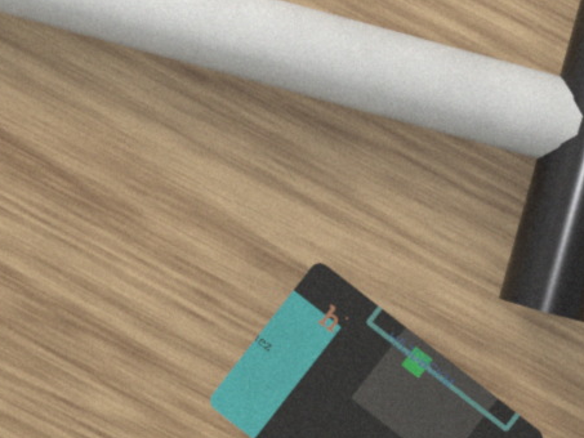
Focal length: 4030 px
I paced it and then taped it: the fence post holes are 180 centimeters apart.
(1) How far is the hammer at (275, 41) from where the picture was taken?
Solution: 116.6 centimeters
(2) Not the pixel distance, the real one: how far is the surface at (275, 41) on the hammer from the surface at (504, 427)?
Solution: 13.5 centimeters
